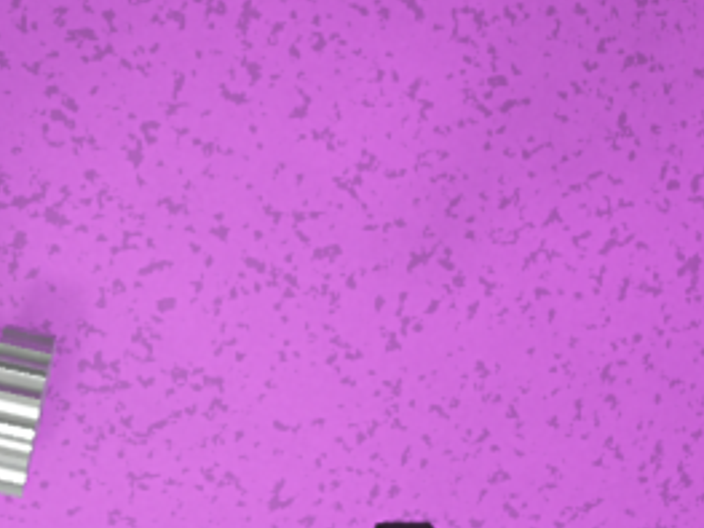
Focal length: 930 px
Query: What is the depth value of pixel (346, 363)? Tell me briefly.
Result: The depth of pixel (346, 363) is 9.2 in.
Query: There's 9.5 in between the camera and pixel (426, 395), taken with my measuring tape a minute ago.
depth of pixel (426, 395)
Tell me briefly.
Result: The camera is separated from pixel (426, 395) by 9.5 in.
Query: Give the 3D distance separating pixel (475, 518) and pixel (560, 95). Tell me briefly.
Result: The direct distance between pixel (475, 518) and pixel (560, 95) works out to 4.5 in.
